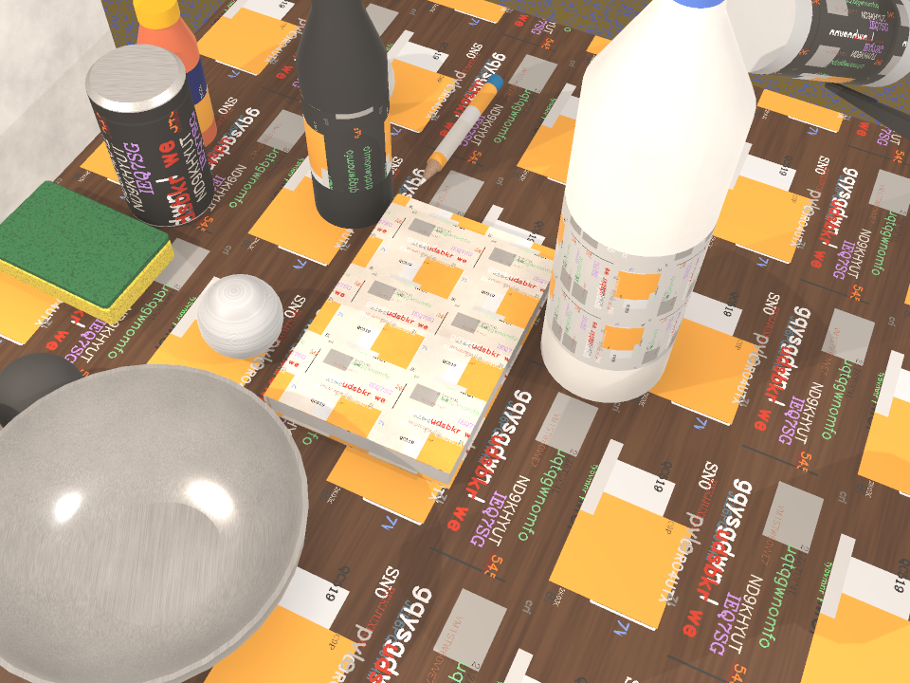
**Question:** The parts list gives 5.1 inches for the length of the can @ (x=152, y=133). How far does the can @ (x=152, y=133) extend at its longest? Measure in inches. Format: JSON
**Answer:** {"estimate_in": 5.1}

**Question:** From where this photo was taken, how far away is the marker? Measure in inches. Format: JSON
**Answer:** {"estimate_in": 31.4}

